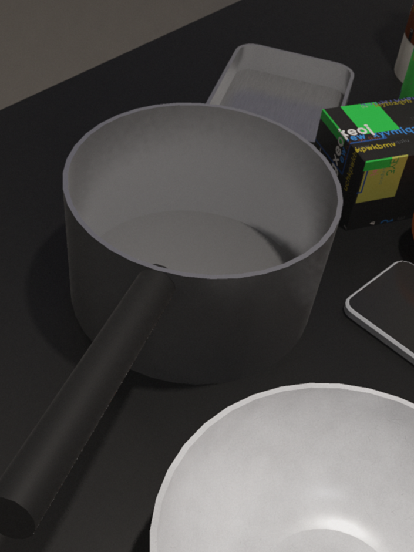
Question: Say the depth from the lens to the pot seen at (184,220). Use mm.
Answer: 595

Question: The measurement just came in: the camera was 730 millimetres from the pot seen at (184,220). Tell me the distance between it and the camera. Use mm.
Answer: 730

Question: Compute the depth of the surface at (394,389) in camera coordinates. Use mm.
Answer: 619

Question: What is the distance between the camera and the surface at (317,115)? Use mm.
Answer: 878

